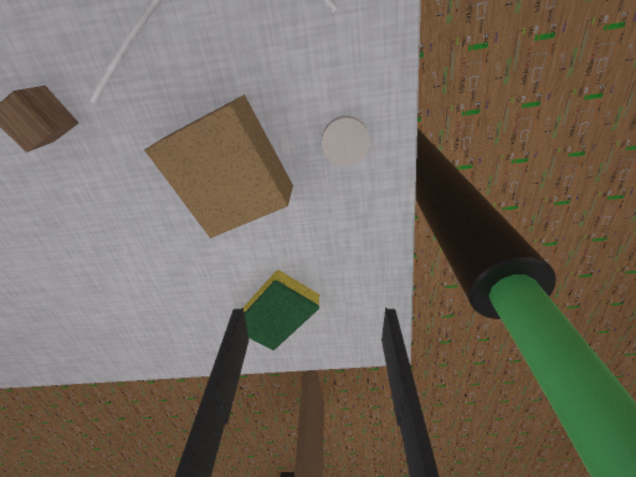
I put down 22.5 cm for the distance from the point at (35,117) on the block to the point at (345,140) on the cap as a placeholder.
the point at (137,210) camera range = 33.4 cm
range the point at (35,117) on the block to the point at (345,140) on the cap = 24.8 cm
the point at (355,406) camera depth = 197.1 cm
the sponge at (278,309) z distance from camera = 36.9 cm
